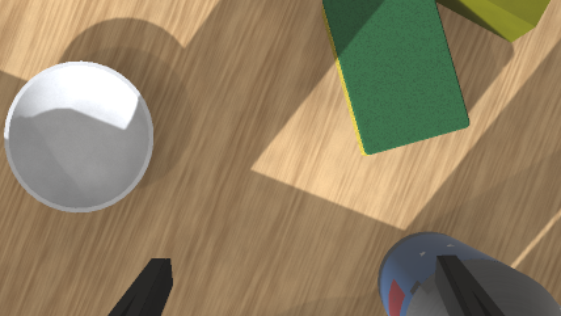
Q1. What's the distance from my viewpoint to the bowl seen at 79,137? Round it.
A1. The distance from the camera to the bowl seen at 79,137 is 40 cm.

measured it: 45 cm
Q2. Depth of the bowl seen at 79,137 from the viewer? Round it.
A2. Along the camera's viewing axis, the bowl seen at 79,137 is 45 cm out.

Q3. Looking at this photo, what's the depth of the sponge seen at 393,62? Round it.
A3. Relative to the camera, the sponge seen at 393,62 sits at a depth of 40 cm.

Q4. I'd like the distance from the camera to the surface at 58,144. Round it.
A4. The depth at the surface at 58,144 is 45 cm.

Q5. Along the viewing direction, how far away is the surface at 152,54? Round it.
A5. The distance between the lens and the surface at 152,54 is 45 cm.

